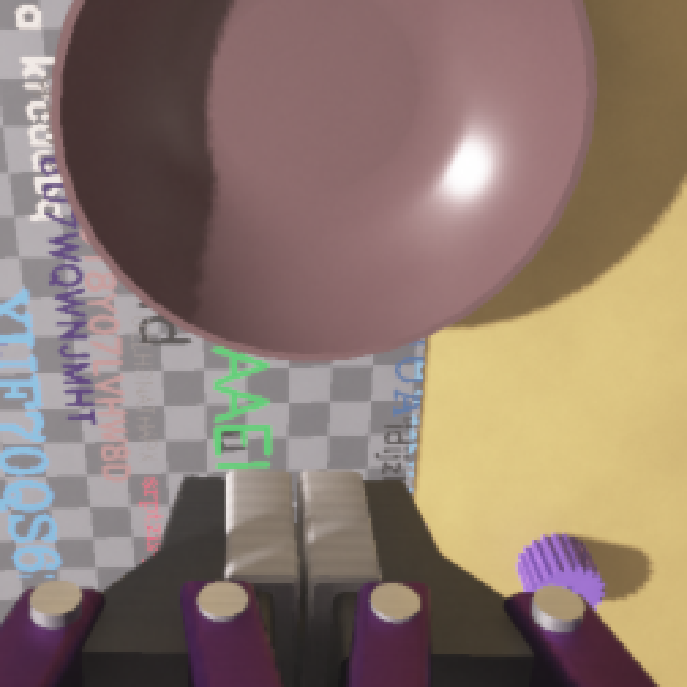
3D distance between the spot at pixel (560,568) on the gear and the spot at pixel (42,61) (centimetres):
29
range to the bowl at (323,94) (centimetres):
34
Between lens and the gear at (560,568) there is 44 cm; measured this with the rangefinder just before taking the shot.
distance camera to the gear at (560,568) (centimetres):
44
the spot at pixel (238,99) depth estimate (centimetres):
33.7
